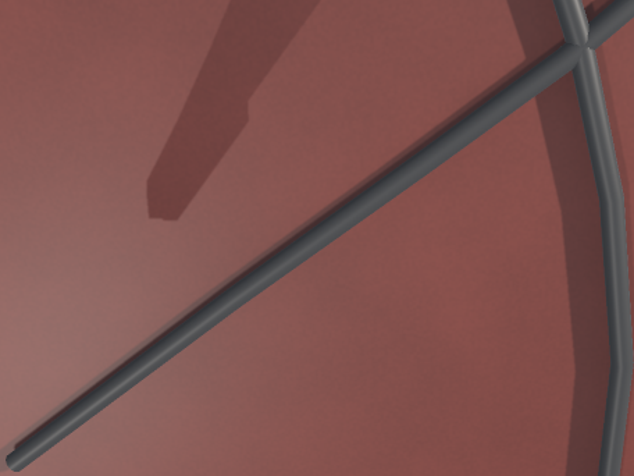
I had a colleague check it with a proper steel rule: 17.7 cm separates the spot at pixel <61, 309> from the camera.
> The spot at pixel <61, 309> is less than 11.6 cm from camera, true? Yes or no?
no
